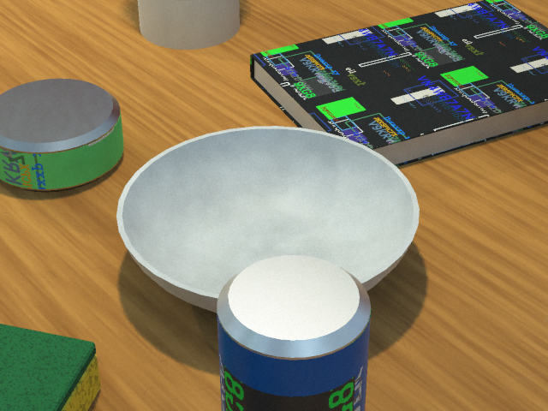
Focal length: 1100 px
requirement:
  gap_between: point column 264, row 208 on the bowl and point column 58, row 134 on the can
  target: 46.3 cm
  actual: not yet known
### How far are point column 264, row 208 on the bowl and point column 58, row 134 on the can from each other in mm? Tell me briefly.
Straight line: 129 millimetres.

